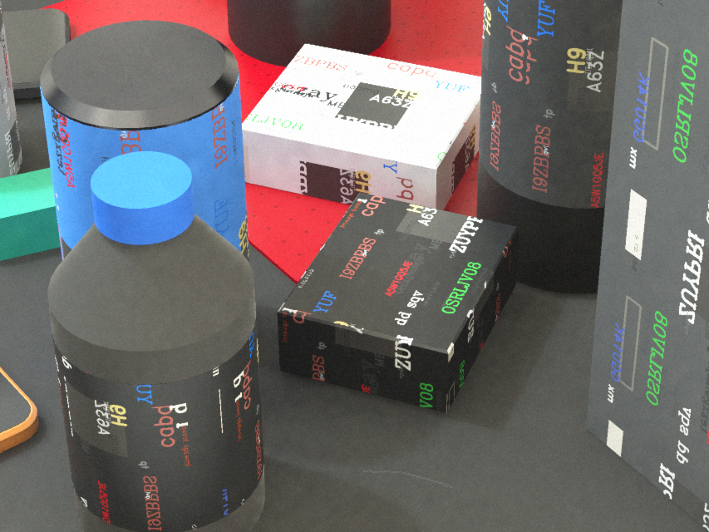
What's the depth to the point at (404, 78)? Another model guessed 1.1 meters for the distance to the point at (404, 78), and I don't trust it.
Roughly 0.799 meters

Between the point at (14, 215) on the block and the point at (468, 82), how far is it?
Roughly 0.197 meters

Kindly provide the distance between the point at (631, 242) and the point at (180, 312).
Roughly 0.147 meters

